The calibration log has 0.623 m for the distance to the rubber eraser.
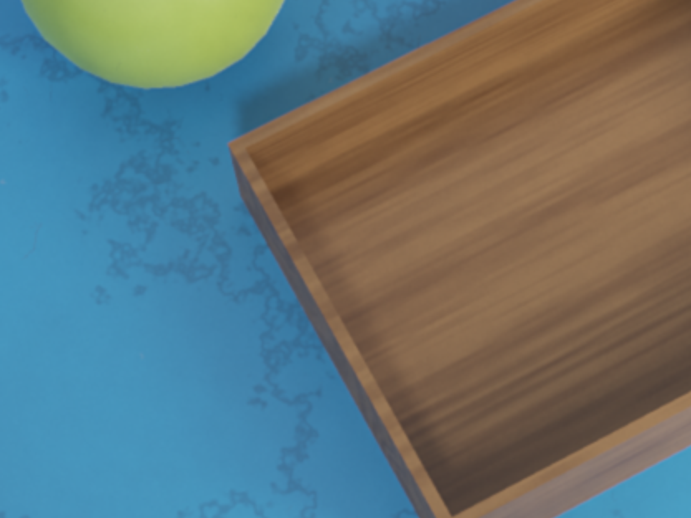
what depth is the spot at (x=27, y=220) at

Roughly 0.782 m

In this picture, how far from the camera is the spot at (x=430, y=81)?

Roughly 0.768 m

